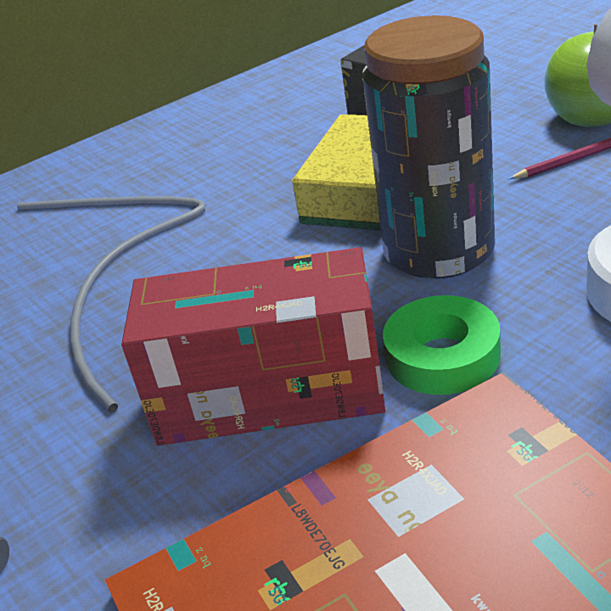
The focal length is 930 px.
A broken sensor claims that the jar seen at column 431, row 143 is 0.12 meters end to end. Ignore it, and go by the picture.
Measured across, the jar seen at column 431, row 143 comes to 0.074 meters.
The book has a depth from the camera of 0.436 meters.
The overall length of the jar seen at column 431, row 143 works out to 0.163 meters.
